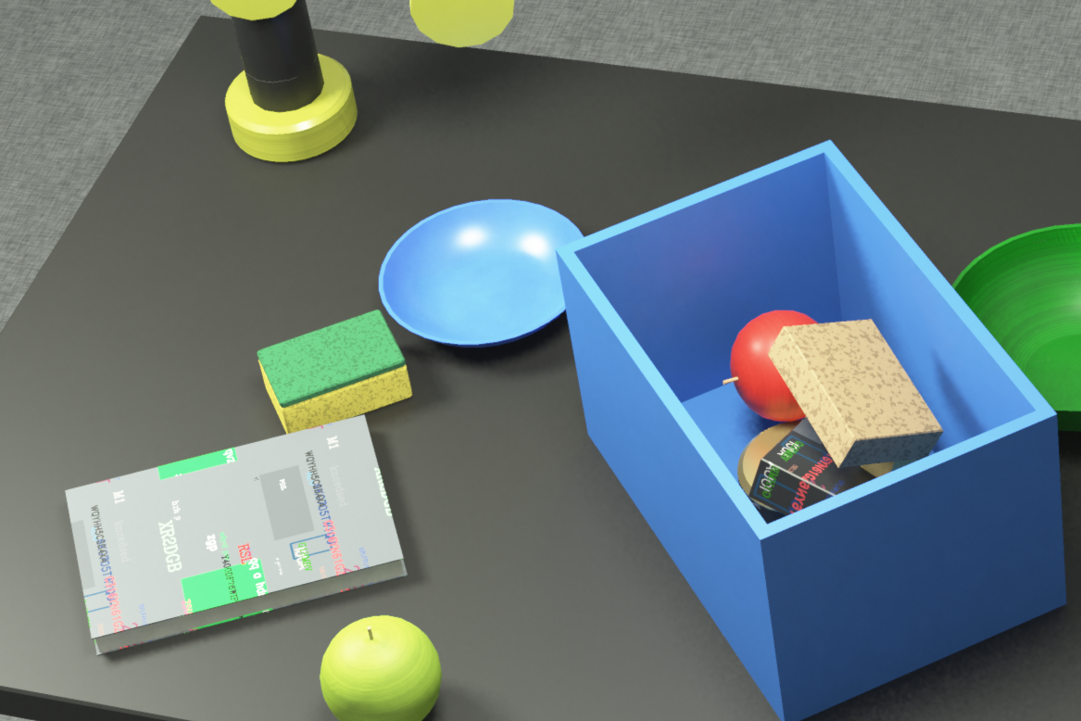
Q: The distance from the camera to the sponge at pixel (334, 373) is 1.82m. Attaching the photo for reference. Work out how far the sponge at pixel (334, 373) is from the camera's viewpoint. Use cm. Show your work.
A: Distance ≈ 182.0 cm (given)
Answer: 182.0 cm
